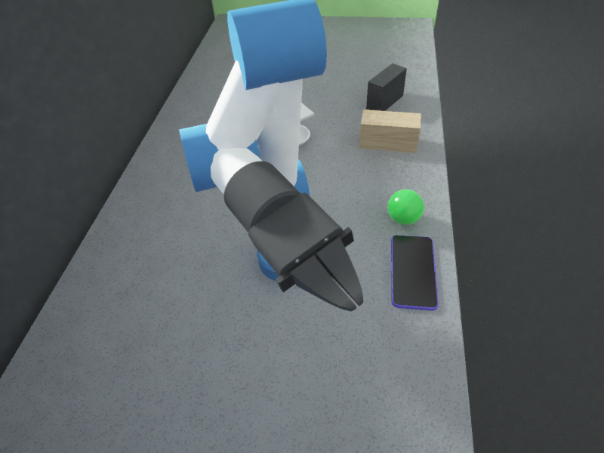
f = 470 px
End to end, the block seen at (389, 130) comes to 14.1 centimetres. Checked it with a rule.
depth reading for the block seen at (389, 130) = 114.8 centimetres.
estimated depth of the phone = 92.1 centimetres.
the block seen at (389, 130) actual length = 14.1 centimetres.
